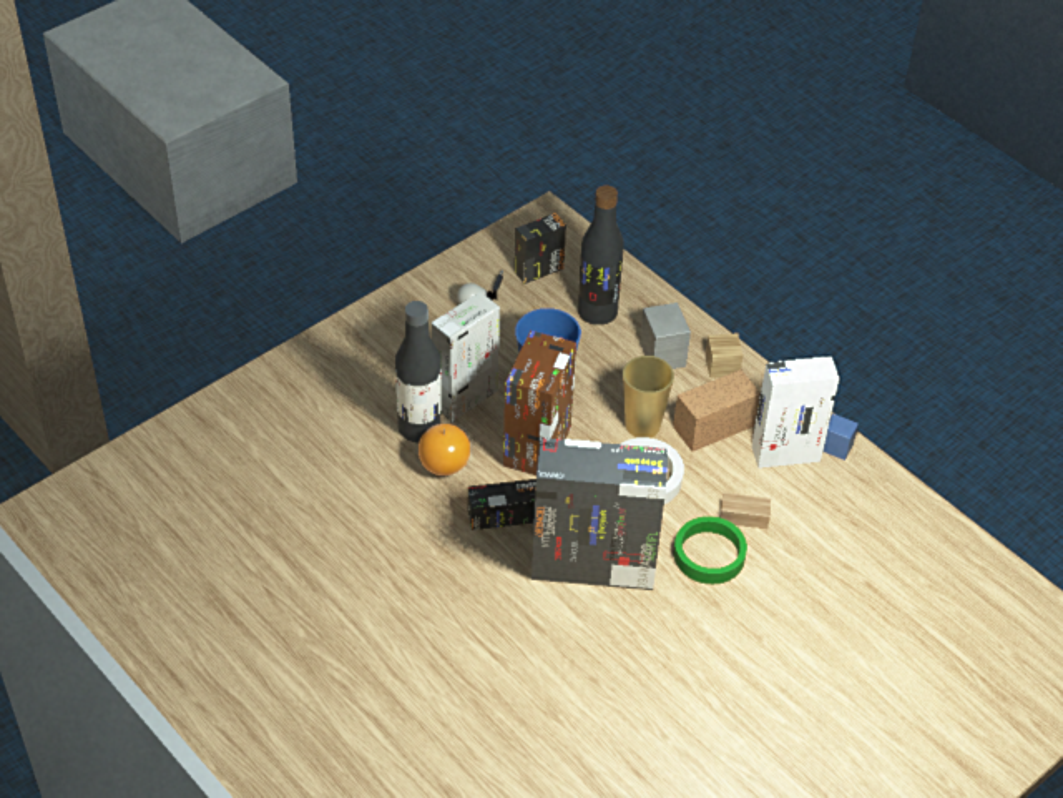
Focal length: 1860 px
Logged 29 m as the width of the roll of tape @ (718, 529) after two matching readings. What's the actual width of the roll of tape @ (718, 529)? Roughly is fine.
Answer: 29 m can't be right. It looks like about 0.1 m.
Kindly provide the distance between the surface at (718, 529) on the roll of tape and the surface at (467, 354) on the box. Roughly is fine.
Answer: 0.4 m
